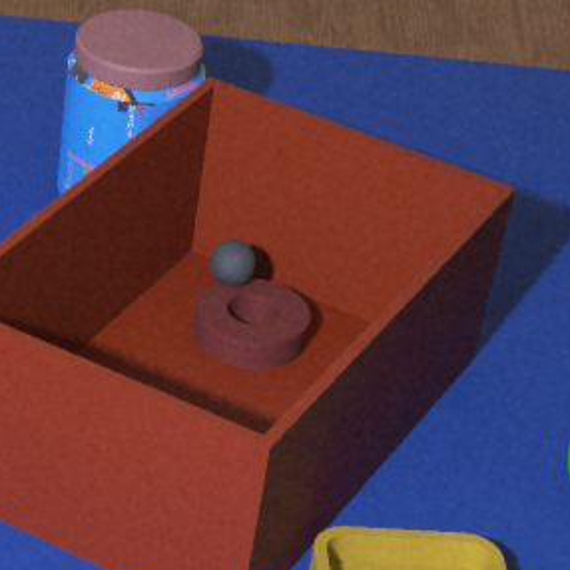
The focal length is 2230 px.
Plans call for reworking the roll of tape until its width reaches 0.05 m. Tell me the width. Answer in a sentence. It measures about 0.06 m.
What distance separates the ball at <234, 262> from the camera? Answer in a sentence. The camera is 1.33 m from the ball at <234, 262>.
